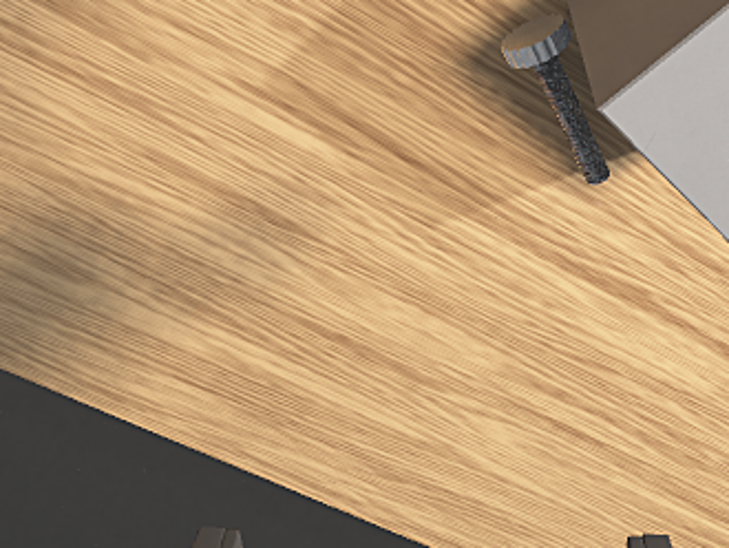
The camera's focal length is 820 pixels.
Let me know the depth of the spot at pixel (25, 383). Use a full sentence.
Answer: The spot at pixel (25, 383) is at a depth of 162.8 centimetres.
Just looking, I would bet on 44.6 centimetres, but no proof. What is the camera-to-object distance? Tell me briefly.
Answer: The depth of the spot at pixel (25, 383) is 162.8 centimetres.
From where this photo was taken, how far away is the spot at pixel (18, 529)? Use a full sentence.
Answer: The scene depth at the spot at pixel (18, 529) is 190.9 centimetres.
